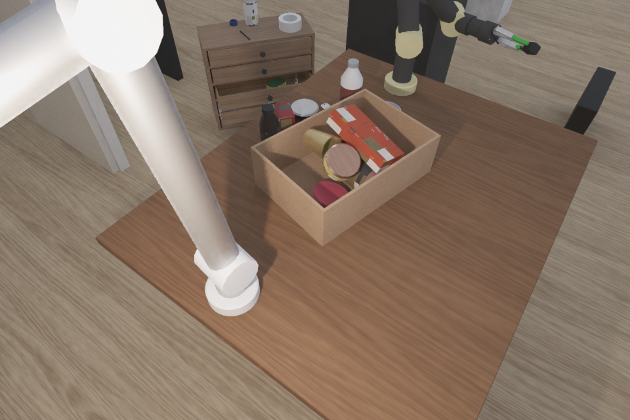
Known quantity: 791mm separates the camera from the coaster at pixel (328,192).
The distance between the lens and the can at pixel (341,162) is 753mm.
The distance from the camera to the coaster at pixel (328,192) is 791mm.
